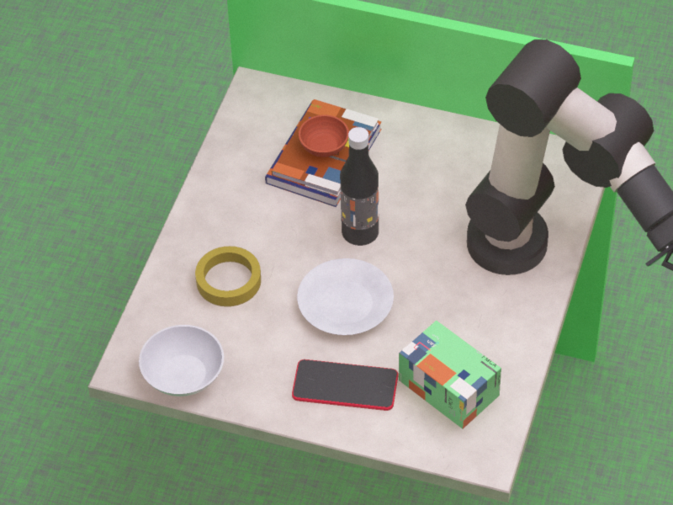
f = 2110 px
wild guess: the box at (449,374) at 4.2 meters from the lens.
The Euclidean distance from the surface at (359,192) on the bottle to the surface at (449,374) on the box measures 0.34 meters.
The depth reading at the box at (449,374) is 3.11 meters.
